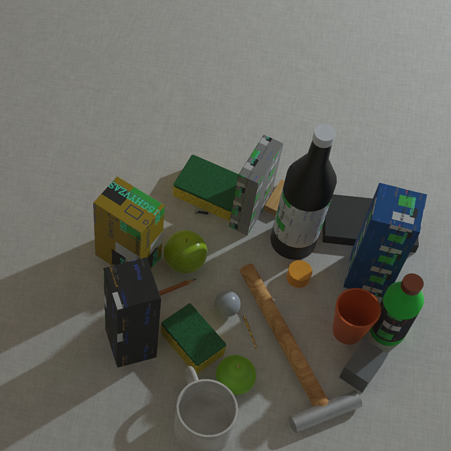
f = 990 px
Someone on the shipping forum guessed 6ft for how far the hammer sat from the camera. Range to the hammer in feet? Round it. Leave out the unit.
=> 5
